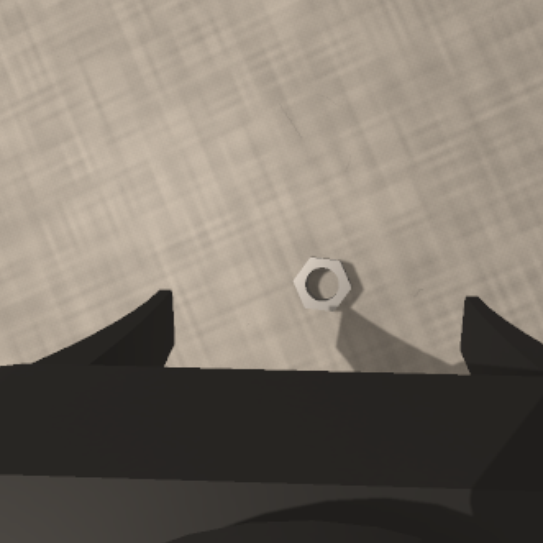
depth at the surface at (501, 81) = 8.4 in
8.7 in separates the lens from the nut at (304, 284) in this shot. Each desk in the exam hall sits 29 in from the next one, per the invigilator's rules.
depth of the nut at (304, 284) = 8.7 in
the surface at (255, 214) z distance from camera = 9.2 in
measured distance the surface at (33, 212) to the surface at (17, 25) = 3.1 in
